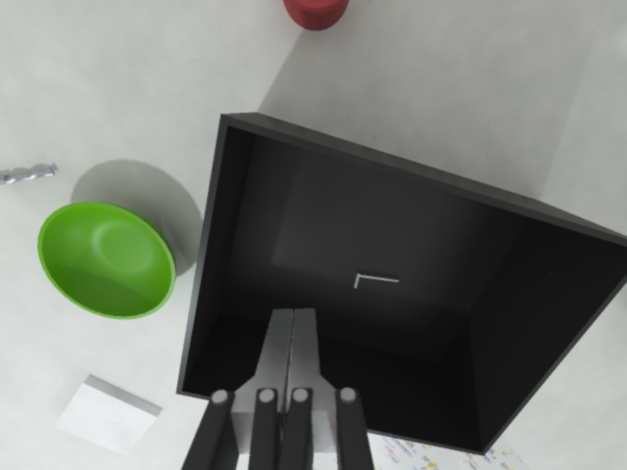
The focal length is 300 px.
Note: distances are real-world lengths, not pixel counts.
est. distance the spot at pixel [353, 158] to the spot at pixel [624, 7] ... 201 mm
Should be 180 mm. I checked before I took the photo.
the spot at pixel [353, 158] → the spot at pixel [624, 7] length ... 180 mm
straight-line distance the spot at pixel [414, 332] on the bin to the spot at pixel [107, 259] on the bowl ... 239 mm
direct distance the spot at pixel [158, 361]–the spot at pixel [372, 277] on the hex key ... 198 mm
